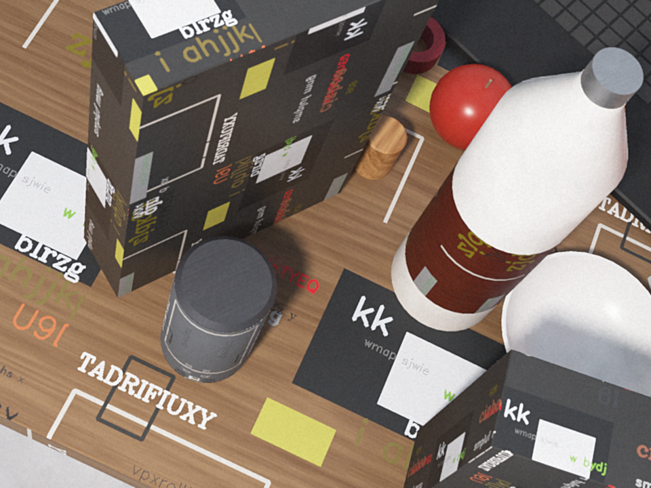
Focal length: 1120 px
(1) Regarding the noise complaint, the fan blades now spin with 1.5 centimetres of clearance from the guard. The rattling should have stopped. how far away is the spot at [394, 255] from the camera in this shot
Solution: 88.9 centimetres
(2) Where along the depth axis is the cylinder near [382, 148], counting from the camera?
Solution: 86.9 centimetres
